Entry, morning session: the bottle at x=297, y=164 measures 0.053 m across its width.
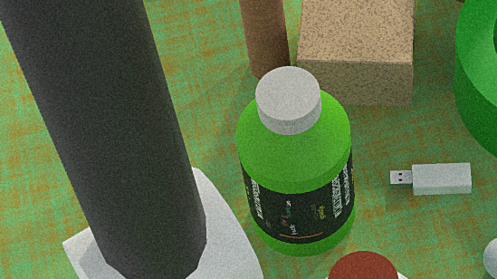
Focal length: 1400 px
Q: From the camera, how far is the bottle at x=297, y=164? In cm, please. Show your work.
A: Actual size ≈ 5.3 cm (given)
Endpoints: (241, 166), (351, 156)
Size in the image = sqrt((351 - 241)^2 + (166 - 156)^2) = 110 px
Distance from the camera = focal length * actual size / size in the image = 1400 * 5.3 / 110 = 67.5 cm
